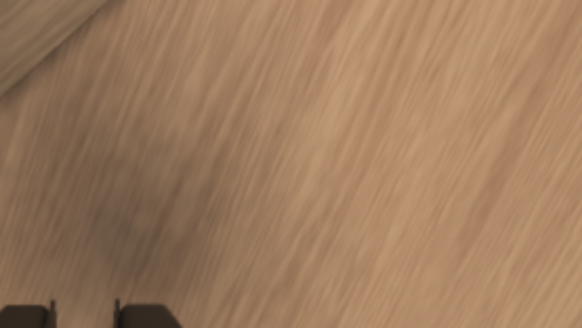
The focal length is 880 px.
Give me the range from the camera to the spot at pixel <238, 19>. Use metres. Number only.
0.384

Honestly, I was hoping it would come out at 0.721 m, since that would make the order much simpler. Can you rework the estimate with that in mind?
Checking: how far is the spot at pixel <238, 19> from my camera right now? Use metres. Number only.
0.384

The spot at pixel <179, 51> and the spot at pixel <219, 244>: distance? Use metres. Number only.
0.098

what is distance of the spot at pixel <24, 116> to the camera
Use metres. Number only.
0.369

